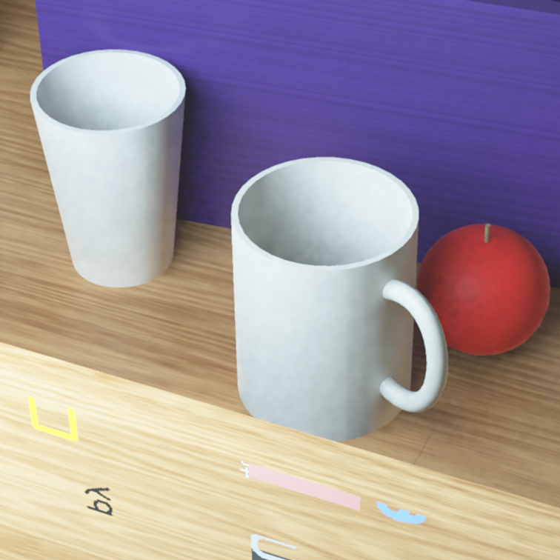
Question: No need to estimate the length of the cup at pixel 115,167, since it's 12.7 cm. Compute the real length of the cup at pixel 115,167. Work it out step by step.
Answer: Physical size = 12.7 cm (from the question)
Answer: 12.7 cm
